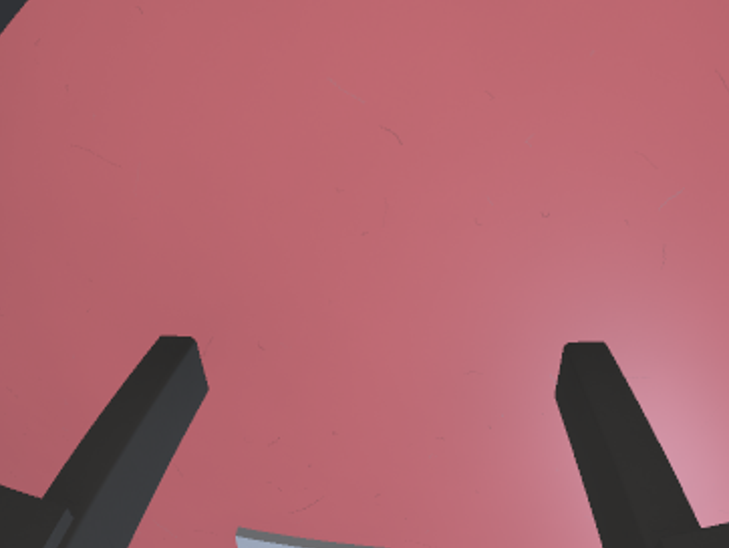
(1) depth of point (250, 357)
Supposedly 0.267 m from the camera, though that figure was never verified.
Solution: 0.124 m
